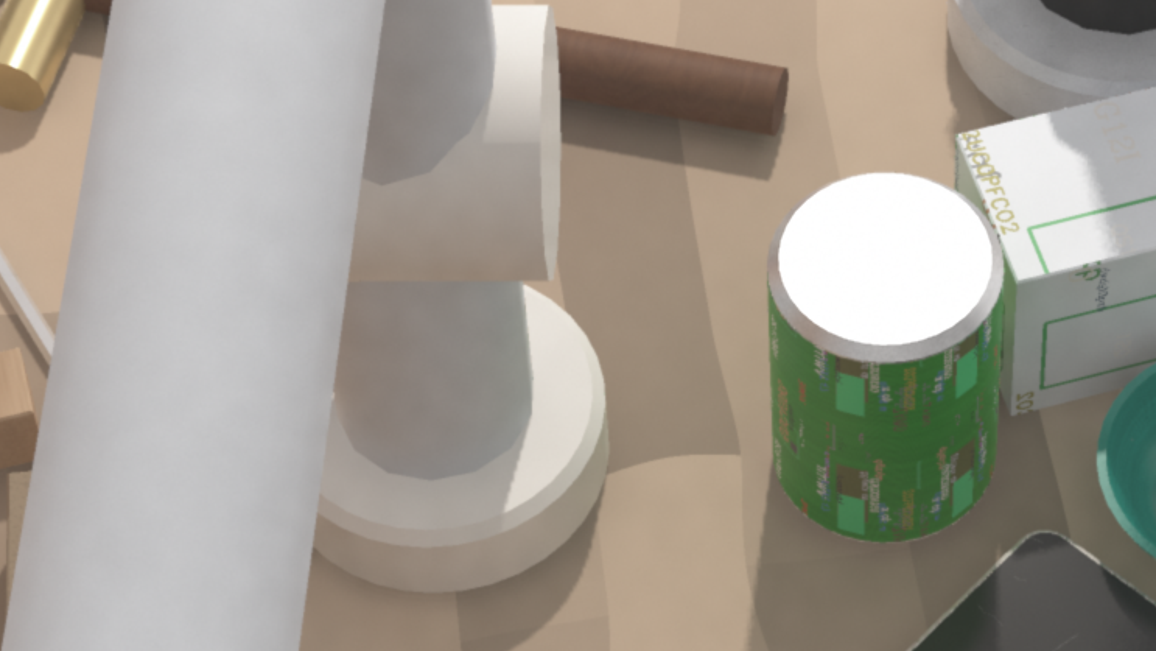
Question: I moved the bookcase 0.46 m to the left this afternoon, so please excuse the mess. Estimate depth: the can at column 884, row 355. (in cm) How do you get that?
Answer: Real span: about 7.2 cm
Edge pixels: (770, 357), (999, 357)
Span in pixels = 999 - 770 = 229 px
Focal length: about 4180 px
Depth = focal length * real span / span in pixels = 4180 * 7.2 / 229 = 131.4 cm
